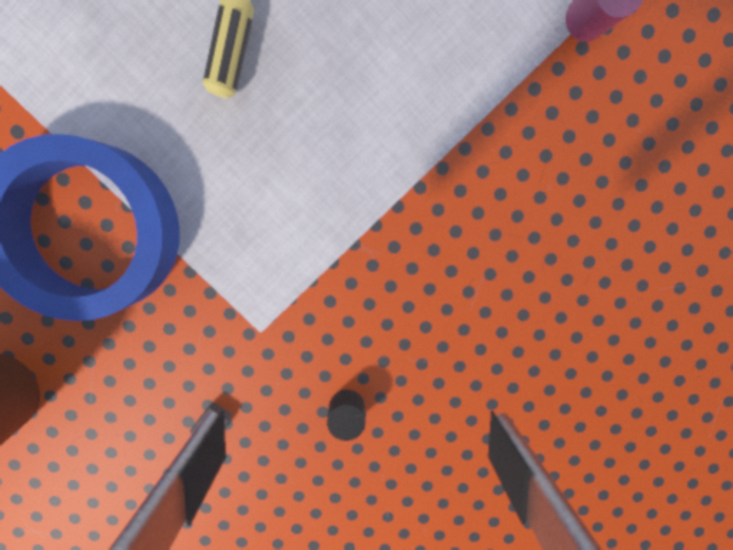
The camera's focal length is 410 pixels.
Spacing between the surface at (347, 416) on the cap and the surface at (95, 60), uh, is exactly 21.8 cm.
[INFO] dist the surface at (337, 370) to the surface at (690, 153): 22.3 cm
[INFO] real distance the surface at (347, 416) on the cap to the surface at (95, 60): 21.8 cm
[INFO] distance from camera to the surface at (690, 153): 21.7 cm
